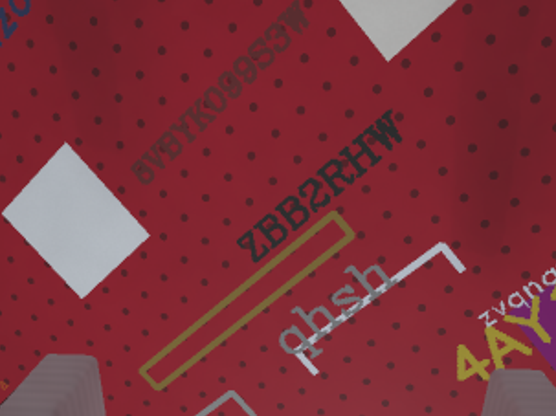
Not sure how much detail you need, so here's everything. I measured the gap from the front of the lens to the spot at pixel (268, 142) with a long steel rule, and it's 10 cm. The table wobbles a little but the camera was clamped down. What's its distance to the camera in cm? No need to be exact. 10
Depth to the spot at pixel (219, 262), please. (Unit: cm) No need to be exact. 11
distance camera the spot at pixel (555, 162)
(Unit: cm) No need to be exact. 9
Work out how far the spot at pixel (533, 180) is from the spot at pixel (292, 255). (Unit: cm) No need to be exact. 5
